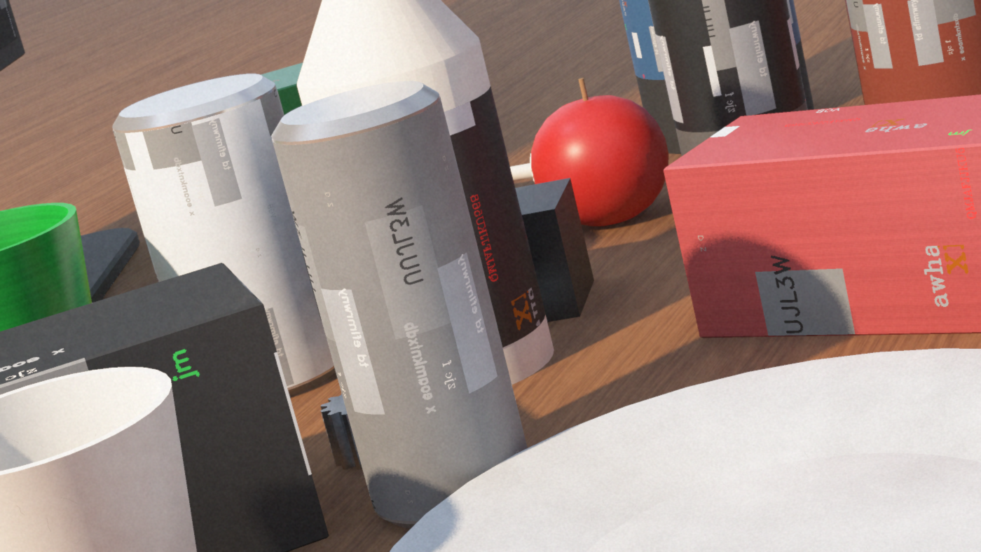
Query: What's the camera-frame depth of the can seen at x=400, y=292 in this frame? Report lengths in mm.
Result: The depth is 577 mm.
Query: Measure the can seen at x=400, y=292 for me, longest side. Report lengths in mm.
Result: Roughly 128 mm at its longest.
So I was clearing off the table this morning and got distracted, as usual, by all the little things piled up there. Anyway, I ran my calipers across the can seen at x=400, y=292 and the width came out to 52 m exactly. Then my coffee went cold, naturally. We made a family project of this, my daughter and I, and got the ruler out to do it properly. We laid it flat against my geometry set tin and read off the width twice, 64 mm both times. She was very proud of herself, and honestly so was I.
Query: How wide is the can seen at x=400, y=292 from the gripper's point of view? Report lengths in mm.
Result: That 52 m doesn't fit this picture. I'd estimate 52 mm.
